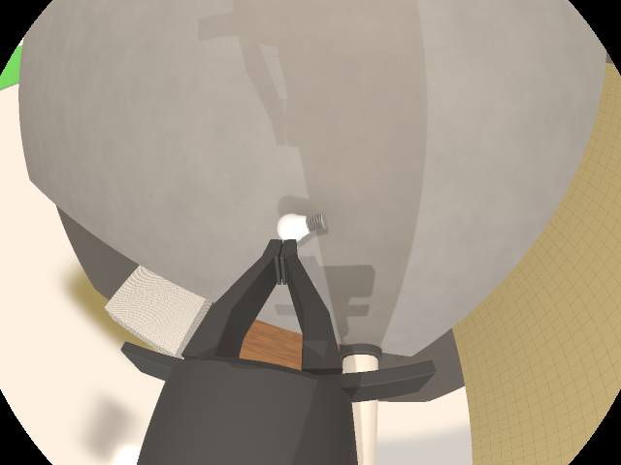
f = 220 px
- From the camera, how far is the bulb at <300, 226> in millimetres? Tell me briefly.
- The bulb at <300, 226> sits 211 millimetres from the camera.
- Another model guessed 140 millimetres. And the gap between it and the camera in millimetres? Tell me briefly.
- The z-distance from the camera to the bulb at <300, 226> is 211 millimetres.
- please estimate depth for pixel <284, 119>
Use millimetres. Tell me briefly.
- Pixel <284, 119> is at a depth of 178 millimetres.
